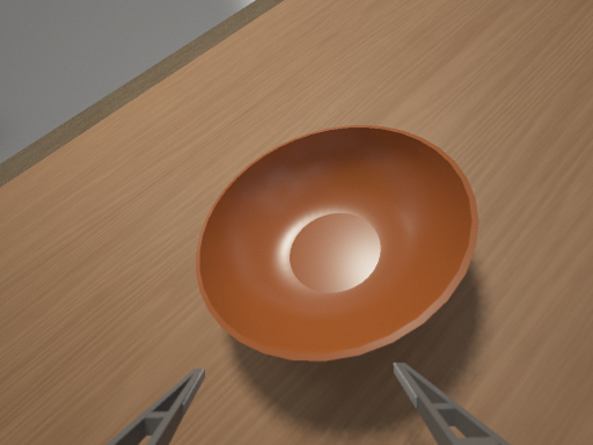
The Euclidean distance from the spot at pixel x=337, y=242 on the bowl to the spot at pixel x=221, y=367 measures 0.123m.
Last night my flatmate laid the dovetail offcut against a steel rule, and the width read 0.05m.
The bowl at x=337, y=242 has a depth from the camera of 0.216m.
